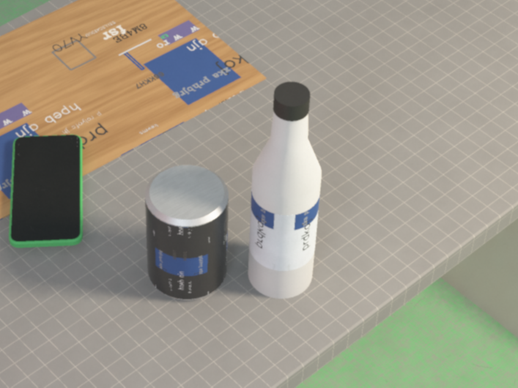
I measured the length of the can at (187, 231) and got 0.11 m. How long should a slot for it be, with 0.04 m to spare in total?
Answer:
0.15 m
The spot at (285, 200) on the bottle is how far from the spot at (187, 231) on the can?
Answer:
Approximately 0.08 m
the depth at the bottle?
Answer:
Approximately 1.06 m
